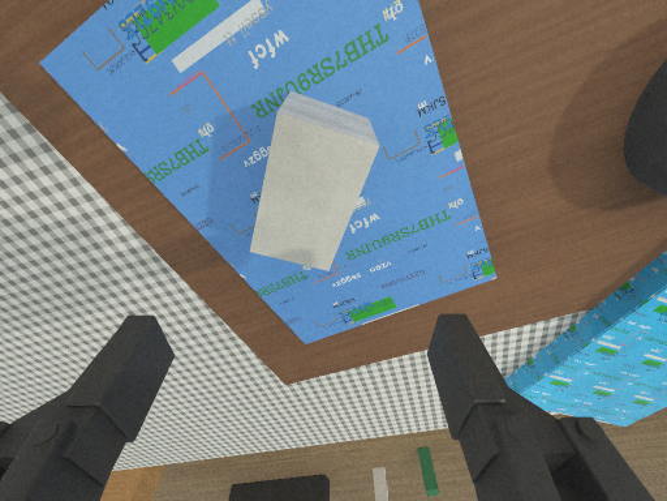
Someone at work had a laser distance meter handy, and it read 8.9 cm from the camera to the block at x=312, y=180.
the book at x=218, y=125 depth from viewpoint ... 11 cm
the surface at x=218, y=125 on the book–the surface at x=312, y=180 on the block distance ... 4.8 cm
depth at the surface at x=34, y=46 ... 10.2 cm
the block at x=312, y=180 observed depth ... 8.9 cm
